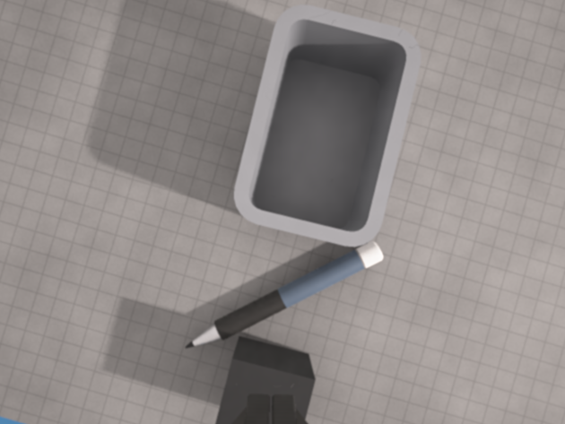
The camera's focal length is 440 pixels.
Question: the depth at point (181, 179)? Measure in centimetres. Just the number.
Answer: 25.9

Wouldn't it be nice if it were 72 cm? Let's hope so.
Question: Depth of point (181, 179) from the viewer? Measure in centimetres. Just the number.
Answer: 25.9

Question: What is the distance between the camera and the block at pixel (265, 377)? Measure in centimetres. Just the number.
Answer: 21.6

